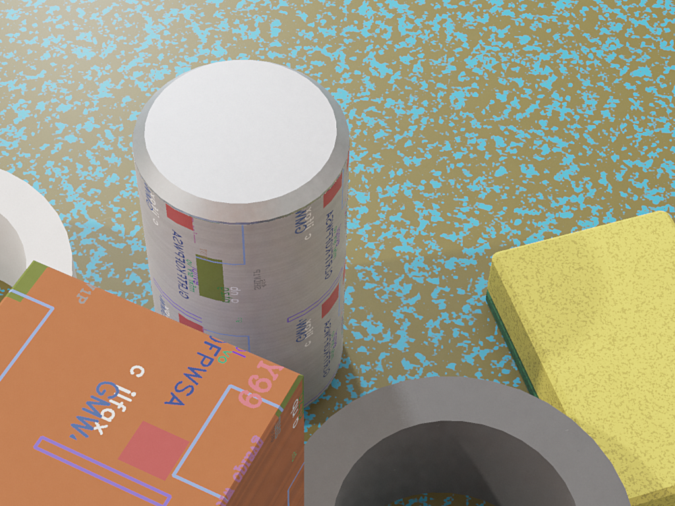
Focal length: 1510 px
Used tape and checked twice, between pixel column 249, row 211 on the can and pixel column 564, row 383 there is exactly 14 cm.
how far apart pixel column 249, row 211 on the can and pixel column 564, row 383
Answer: 14 cm.
